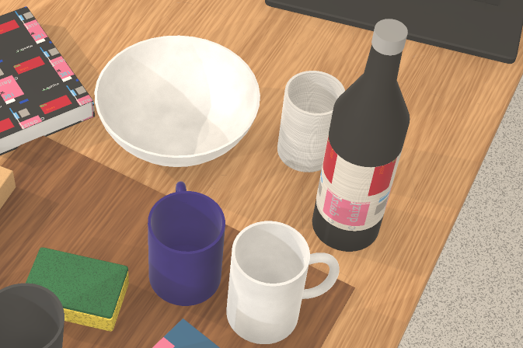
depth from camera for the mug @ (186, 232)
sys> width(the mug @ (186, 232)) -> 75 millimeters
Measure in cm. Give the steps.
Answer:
Physical span = 7.5 cm (your figure)
Opposite edges: (148, 243), (223, 243)
Span in pixels = 223 - 148 = 75 px
Focal length ≈ 1040 px
Distance = focal length · physical span / span in pixels = 1040 · 7.5 / 75 = 104.0 cm
